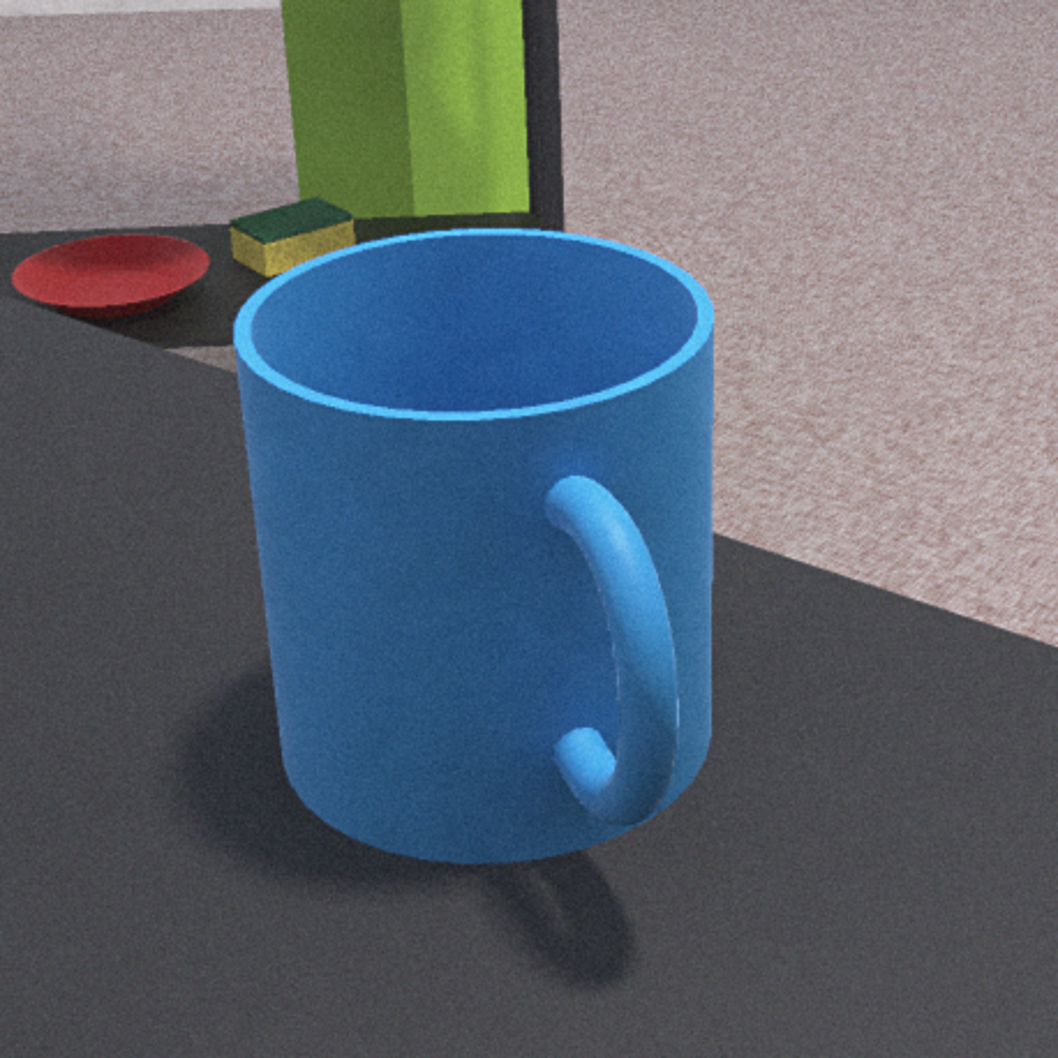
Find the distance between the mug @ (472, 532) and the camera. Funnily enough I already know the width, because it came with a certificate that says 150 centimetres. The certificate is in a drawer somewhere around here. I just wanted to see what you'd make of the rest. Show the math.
150 centimetres can't be right, so I'll go by the picture.
Actual size ~ 8.4 cm
Endpoints: (259, 546), (710, 546)
Size in the image = 710 - 259 = 451 px
Focal length ~ 2030 px
Distance from the camera = focal length * actual size / size in the image = 2030 * 8.4 / 451 = 37.8 cm
